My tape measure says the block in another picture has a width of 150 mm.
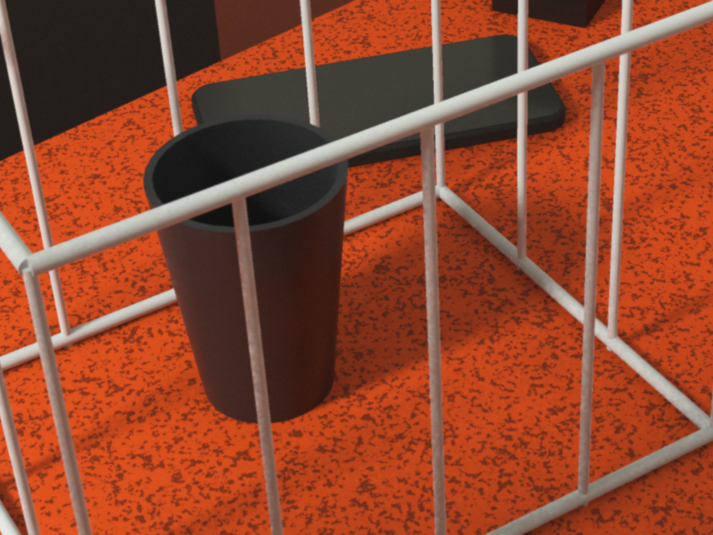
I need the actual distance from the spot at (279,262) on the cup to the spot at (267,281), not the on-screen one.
9 mm
